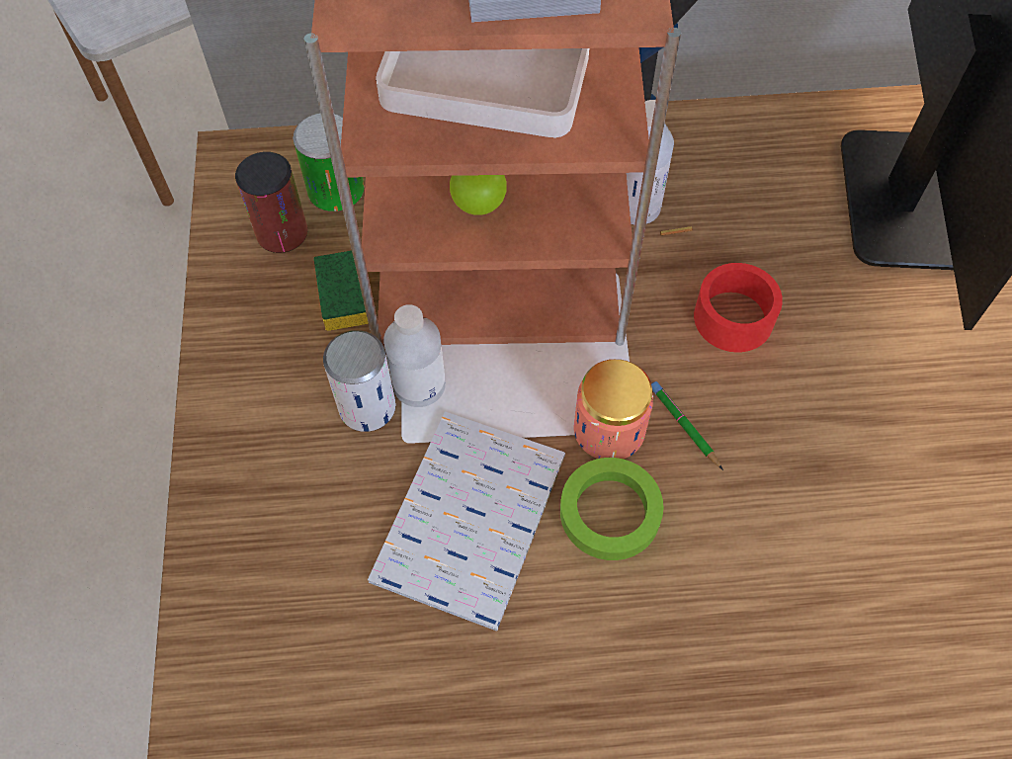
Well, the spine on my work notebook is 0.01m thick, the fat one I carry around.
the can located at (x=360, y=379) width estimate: 0.06m
